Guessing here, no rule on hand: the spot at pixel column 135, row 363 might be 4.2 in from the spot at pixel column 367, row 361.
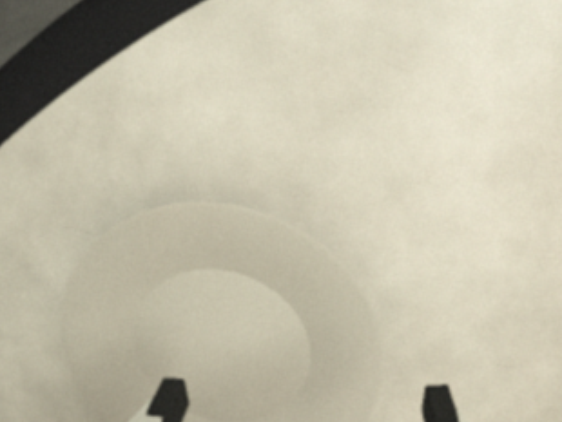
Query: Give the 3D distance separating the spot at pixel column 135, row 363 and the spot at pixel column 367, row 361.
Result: The distance from the spot at pixel column 135, row 363 to the spot at pixel column 367, row 361 is 5.5 in.
